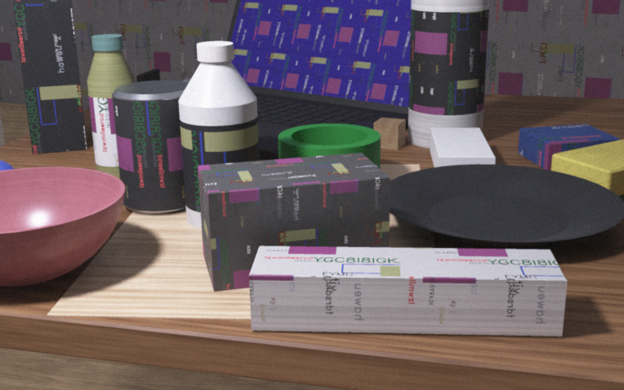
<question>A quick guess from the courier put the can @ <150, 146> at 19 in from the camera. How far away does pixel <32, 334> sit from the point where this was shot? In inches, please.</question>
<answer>21.5</answer>
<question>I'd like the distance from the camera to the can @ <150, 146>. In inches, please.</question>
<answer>27.6</answer>
